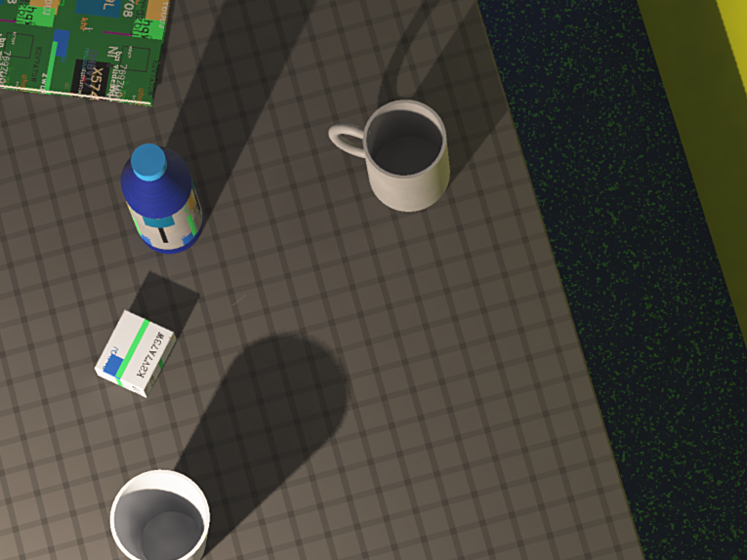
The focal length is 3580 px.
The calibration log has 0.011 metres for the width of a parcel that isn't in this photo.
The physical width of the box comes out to 0.05 metres.
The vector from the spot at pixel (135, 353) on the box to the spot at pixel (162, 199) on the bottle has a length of 0.16 metres.
